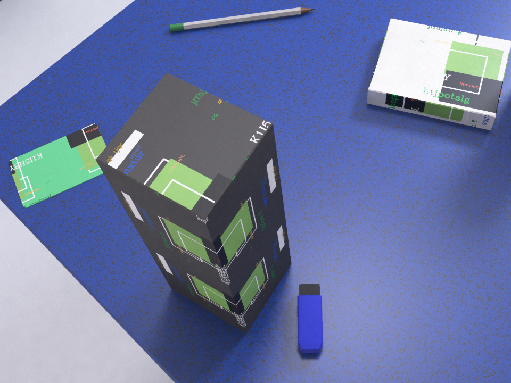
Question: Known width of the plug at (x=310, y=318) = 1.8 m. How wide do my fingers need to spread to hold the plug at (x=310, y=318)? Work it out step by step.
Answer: 1.8 m can't be right, so I'll go by the picture.
Depth ≈ 52.6 cm
Opposite edges: (297, 318), (322, 318)
Size in pixels = 322 − 297 = 25 px
Focal length ≈ 700 px
True size = depth × size in pixels ÷ focal length = 52.6 × 25 ÷ 700 = 1.9 cm
